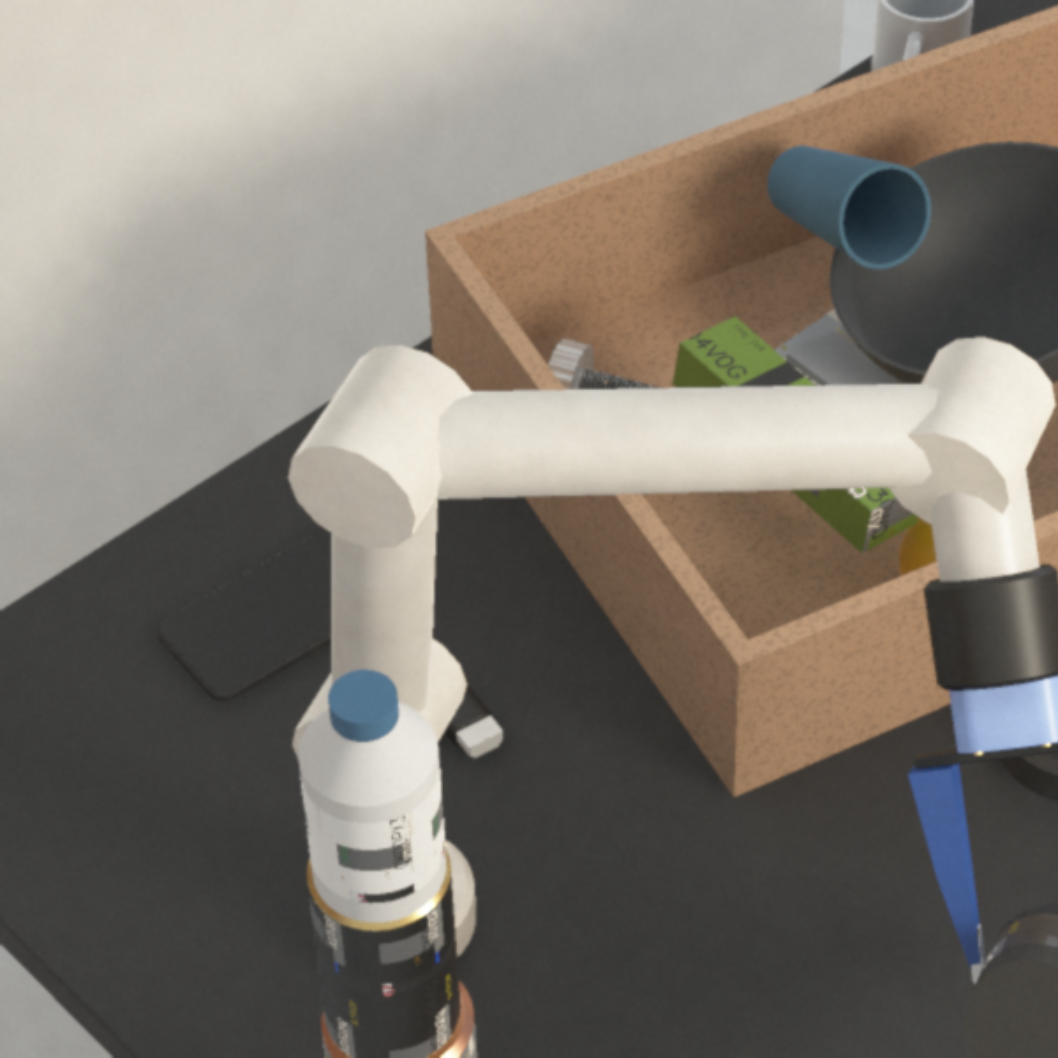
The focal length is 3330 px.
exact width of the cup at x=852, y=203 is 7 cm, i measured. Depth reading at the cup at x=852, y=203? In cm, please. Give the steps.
True size = 7.0 cm, as given
Endpoints: (839, 248), (857, 157)
Apparent size = √((857 − 839)² + (248 − 157)²) = 93 px
Distance = focal length × true size ÷ apparent size = 3330 × 7.0 ÷ 93 = 250.6 cm
